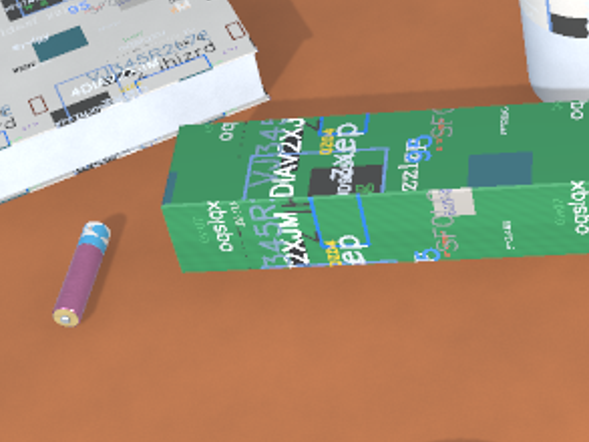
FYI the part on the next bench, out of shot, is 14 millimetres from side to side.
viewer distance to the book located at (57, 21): 751 millimetres.
